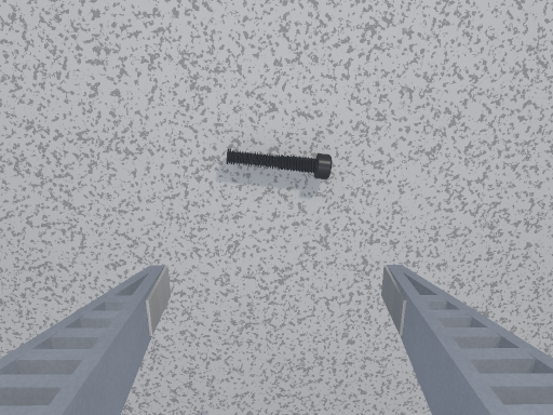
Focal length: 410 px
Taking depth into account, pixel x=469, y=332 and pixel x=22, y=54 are 26cm apart.
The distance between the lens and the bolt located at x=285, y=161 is 25cm.
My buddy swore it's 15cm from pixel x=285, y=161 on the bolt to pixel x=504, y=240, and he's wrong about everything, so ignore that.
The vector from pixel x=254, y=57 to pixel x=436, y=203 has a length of 15cm.
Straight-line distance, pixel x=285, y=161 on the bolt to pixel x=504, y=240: 16cm.
